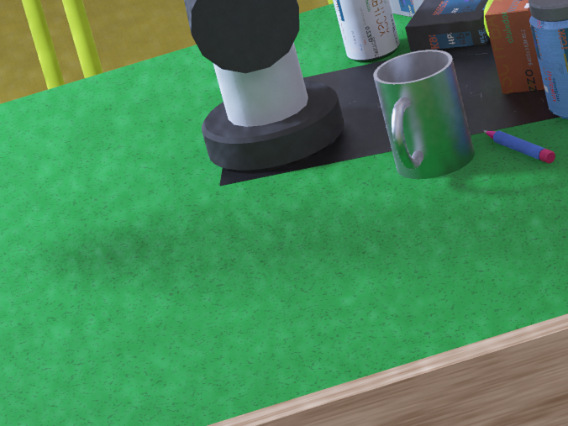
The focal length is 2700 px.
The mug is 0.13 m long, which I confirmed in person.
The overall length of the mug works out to 0.13 m.
